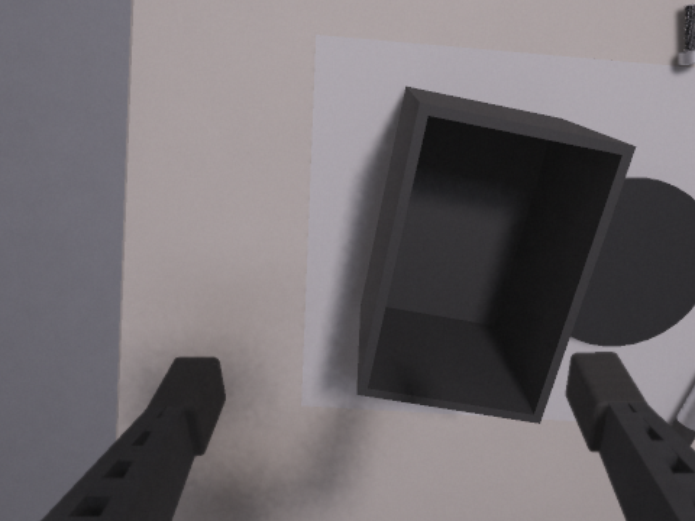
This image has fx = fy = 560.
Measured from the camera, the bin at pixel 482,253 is 304 mm away.
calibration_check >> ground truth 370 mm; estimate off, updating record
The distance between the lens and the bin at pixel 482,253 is 370 mm.
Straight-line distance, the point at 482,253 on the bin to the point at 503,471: 187 mm.
